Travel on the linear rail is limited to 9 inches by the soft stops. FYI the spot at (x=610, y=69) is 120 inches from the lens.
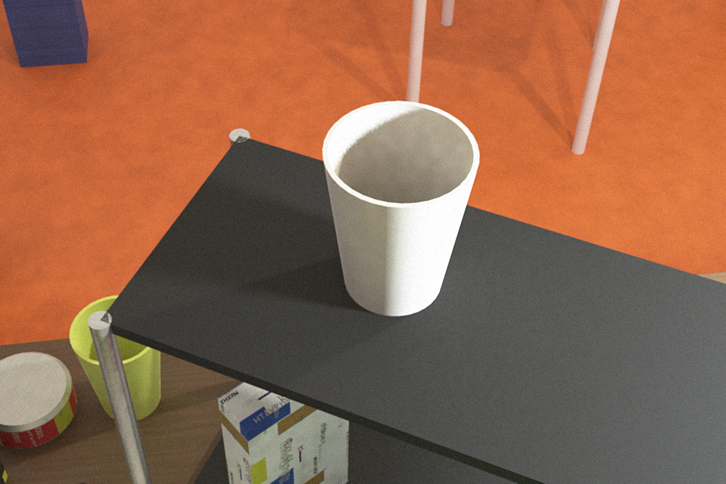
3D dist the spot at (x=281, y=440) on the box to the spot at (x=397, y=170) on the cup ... 11 inches
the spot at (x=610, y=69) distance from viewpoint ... 120 inches
